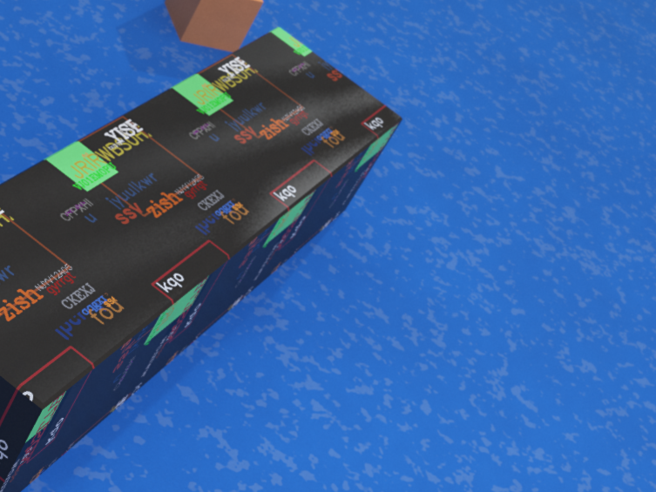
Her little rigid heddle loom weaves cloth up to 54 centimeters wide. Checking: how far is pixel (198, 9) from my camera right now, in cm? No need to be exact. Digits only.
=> 51
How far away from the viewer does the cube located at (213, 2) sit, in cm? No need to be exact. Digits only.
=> 51
